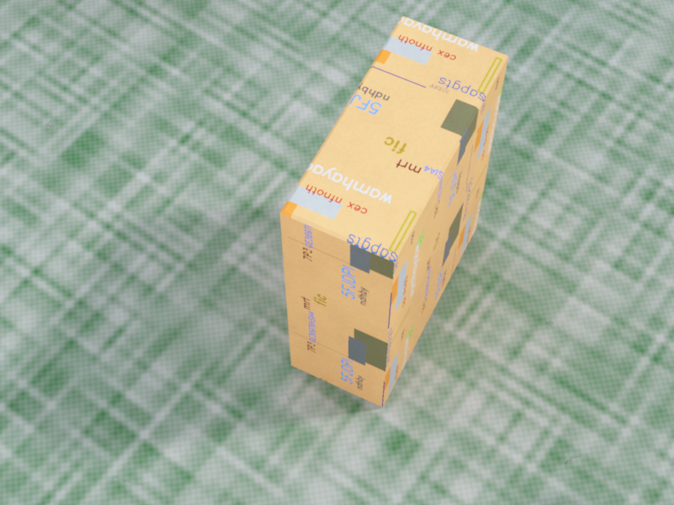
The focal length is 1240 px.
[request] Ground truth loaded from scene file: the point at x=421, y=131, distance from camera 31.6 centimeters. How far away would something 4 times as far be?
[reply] 126.4 centimeters
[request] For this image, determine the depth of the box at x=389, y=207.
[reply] 30.4 centimeters
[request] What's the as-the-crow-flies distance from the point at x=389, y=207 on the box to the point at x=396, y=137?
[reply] 2.1 centimeters
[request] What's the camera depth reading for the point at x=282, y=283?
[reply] 39.6 centimeters
